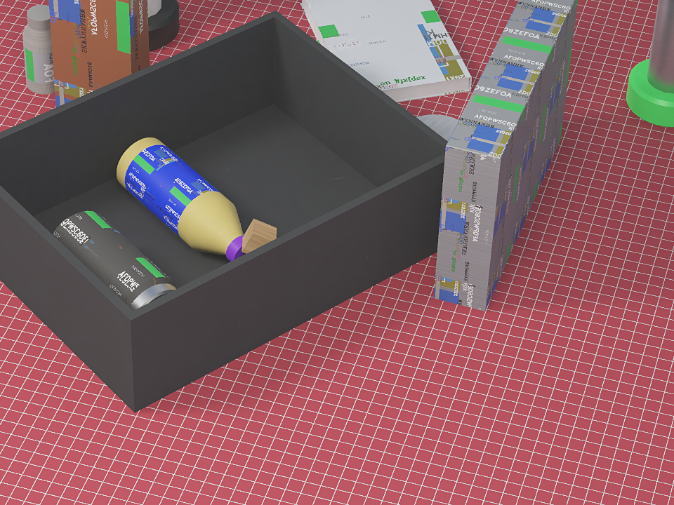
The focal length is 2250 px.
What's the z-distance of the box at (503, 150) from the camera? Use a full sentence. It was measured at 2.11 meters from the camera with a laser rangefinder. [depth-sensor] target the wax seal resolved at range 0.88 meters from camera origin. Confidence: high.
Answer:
Measured from the camera, the box at (503, 150) is 2.11 meters away.
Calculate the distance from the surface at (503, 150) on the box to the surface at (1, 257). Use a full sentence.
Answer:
Between the surface at (503, 150) on the box and the surface at (1, 257), the distance is 0.51 meters.
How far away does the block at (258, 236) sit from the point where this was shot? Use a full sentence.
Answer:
The depth of the block at (258, 236) is 2.2 meters.
